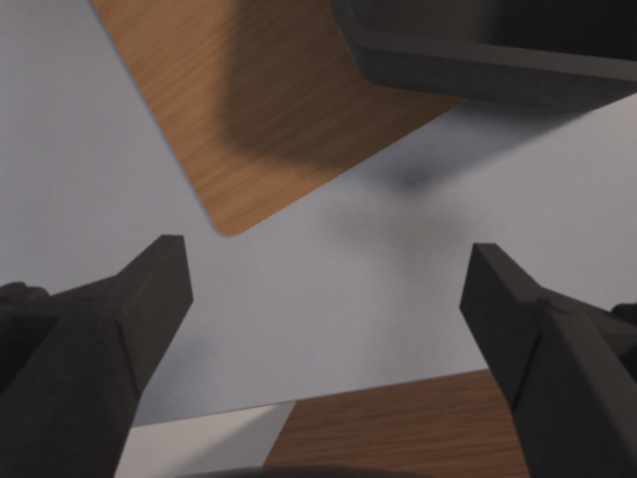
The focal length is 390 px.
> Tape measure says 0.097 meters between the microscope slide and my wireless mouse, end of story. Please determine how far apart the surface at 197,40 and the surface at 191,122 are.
I get 0.044 meters.
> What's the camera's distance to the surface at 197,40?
Approximately 0.214 meters.
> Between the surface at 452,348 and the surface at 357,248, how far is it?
Looks like 0.073 meters.
